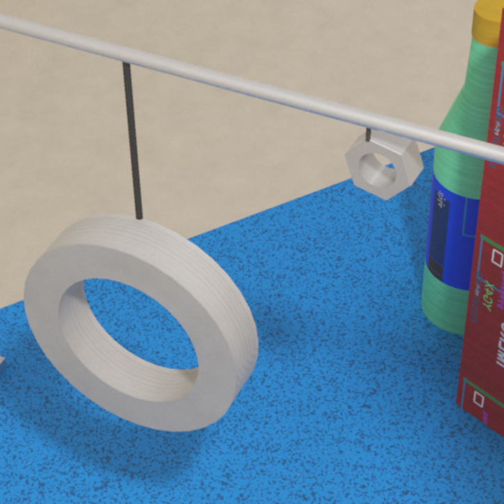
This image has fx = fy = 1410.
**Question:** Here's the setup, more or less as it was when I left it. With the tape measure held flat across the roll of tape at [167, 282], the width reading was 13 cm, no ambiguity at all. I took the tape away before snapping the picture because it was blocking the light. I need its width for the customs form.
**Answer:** From what you told me, 13 cm.

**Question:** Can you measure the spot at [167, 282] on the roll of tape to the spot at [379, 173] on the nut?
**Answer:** 13 cm

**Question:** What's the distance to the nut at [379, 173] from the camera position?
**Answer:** Depth: 67 cm.

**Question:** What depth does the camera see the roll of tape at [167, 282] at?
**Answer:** The camera is 74 cm from the roll of tape at [167, 282].

